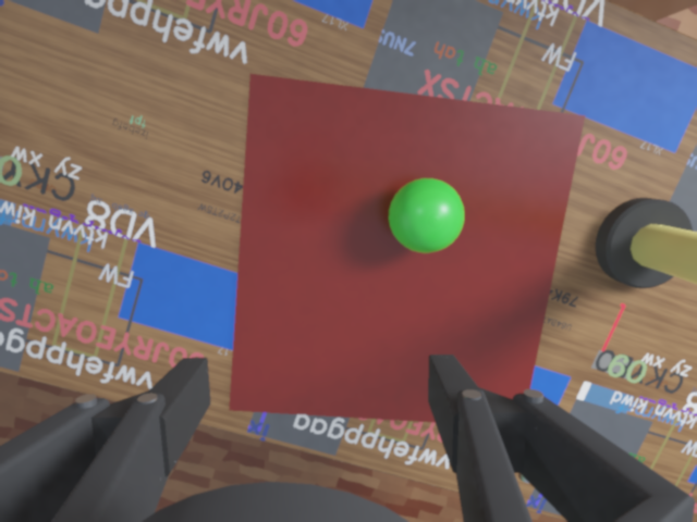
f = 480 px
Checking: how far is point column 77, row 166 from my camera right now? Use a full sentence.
Measured from the camera, point column 77, row 166 is 43.6 centimeters away.

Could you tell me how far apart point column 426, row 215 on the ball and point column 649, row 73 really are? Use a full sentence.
As the crow flies, point column 426, row 215 on the ball to point column 649, row 73 is 26.8 centimeters.

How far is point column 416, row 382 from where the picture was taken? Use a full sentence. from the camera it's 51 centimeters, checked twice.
The distance from the camera to point column 416, row 382 is 51 centimeters.

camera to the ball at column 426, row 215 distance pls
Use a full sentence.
Along the camera's viewing axis, the ball at column 426, row 215 is 40.5 centimeters out.

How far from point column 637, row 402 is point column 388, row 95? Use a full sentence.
Between point column 388, row 95 and point column 637, row 402, the distance is 43.3 centimeters.

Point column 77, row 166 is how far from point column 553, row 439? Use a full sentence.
In the real scene, point column 553, row 439 and point column 77, row 166 are separated by 46.1 centimeters, point to point.

